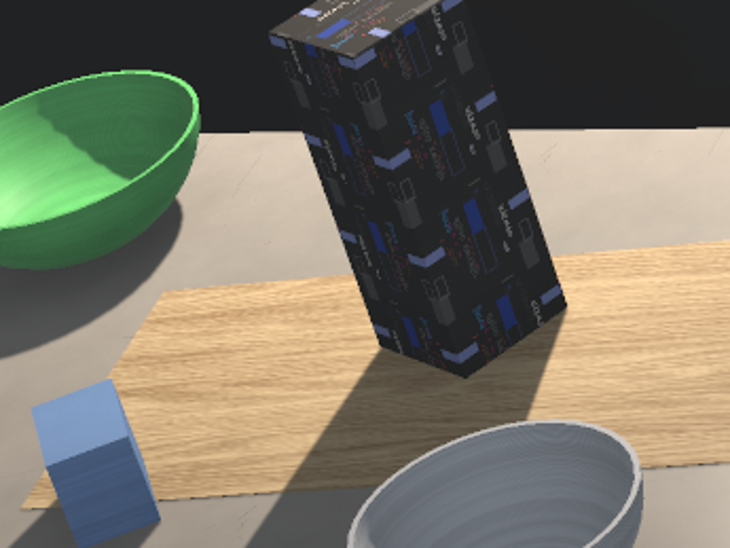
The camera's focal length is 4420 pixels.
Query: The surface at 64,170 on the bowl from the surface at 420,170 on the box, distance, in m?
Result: approx 0.42 meters
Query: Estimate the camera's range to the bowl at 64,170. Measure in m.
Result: Close to 2.56 meters.
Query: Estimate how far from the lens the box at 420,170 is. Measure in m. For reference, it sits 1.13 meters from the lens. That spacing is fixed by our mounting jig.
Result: Depth: 1.13 meters.
